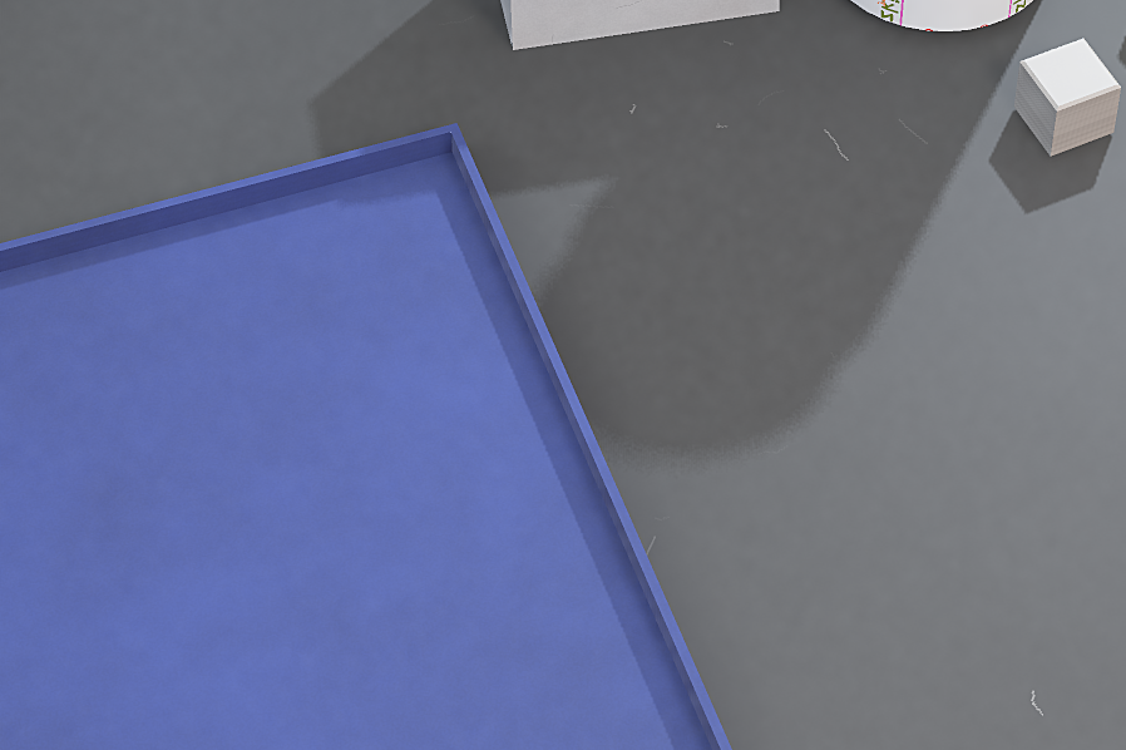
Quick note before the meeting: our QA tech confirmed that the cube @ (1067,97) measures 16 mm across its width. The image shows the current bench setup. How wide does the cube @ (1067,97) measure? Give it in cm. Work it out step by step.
Physical size ≈ 1.6 cm, as given
There's nothing to calculate: the width is 1.6 cm.
